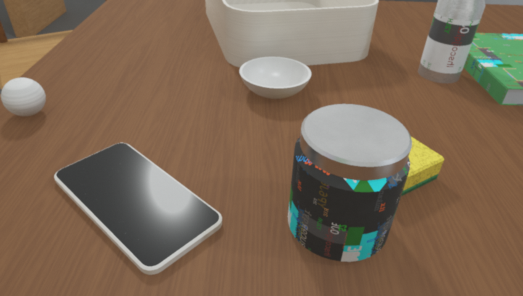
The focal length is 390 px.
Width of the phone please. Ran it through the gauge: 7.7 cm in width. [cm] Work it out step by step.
True span = 7.7 cm (your figure)
No estimate is needed, so the answer is 7.7 cm.
